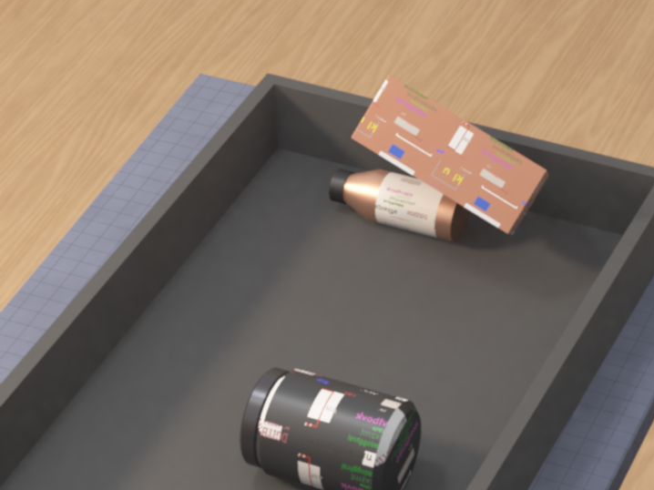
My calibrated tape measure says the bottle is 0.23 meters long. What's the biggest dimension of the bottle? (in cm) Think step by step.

Real size ≈ 23.0 cm, as given
No estimate is needed, so the answer is 23.0 cm.
